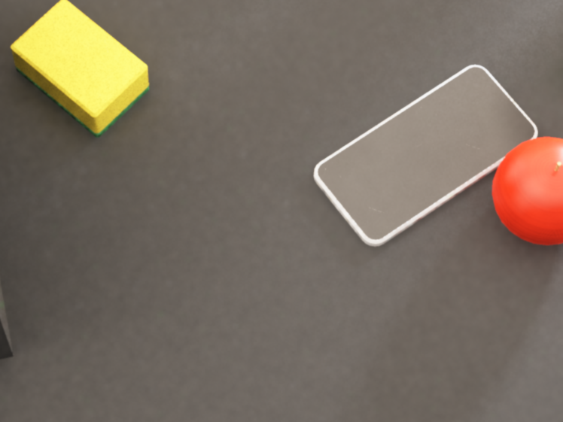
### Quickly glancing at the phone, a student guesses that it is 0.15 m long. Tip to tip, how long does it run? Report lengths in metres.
About 0.16 m

